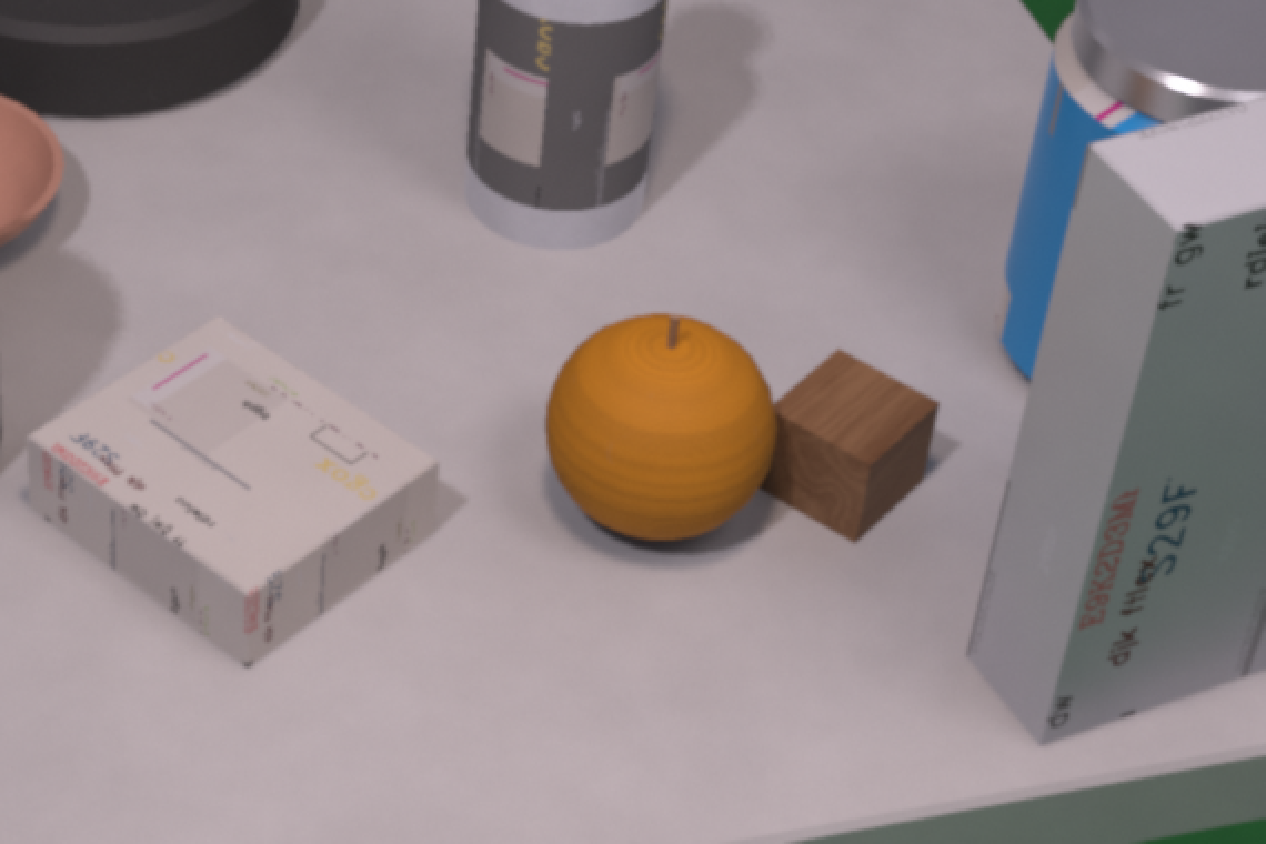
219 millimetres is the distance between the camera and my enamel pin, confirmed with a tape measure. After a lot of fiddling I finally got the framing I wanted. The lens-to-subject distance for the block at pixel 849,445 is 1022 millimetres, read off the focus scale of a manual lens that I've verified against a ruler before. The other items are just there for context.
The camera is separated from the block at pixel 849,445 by 1022 millimetres.
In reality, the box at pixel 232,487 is 110 millimetres wide.
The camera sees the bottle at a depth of 1090 millimetres.
